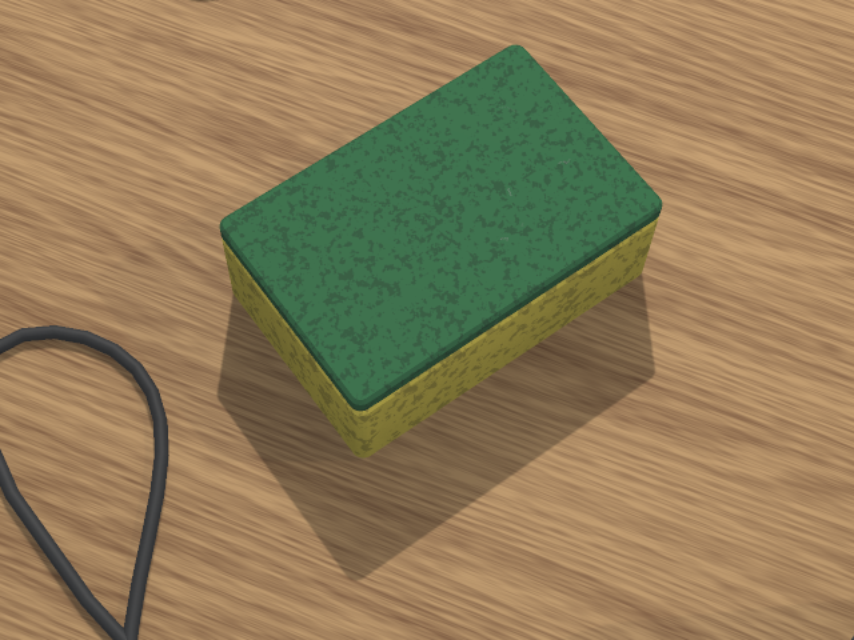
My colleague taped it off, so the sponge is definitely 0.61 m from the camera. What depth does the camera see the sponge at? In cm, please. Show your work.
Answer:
Depth = 61.0 cm (from the question)
Answer: 61.0 cm
